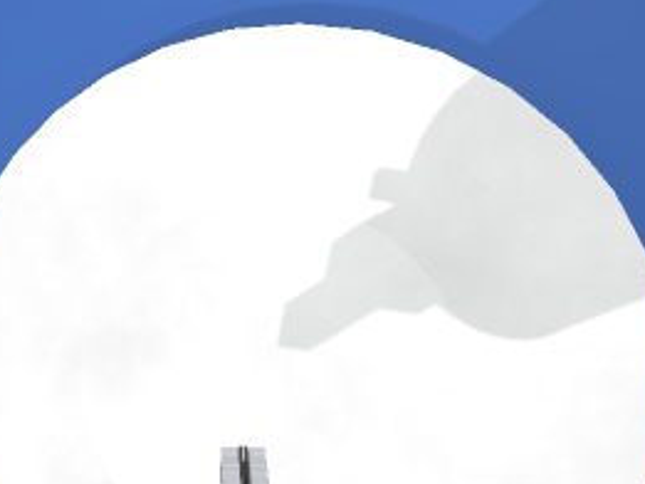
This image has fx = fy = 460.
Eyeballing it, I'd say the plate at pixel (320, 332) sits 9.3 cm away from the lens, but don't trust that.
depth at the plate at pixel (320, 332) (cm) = 17.4
